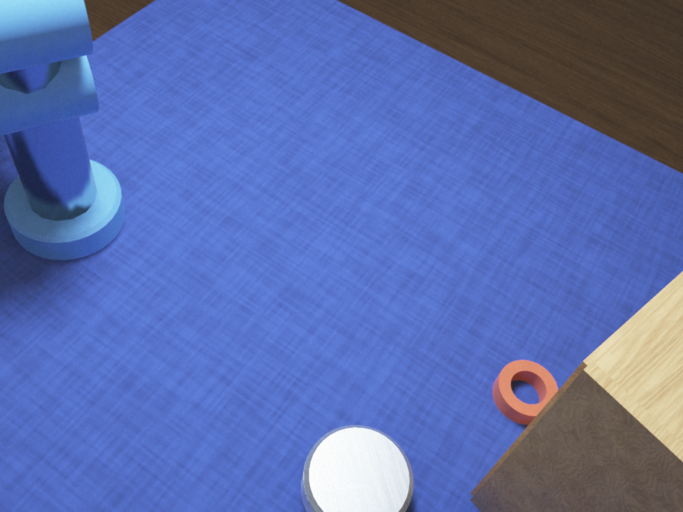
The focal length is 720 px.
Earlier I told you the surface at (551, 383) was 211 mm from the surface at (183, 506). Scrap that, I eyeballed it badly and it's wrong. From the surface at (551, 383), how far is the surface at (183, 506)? The distance is about 326 mm.
